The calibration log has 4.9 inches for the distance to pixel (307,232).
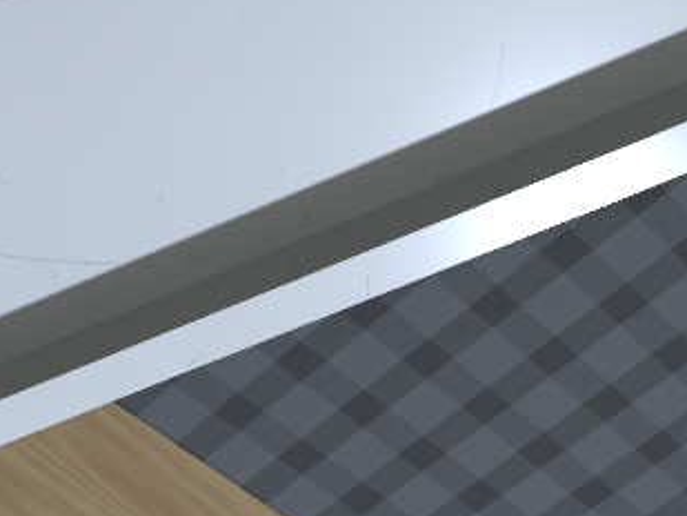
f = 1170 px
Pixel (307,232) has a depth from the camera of 4.9 inches.
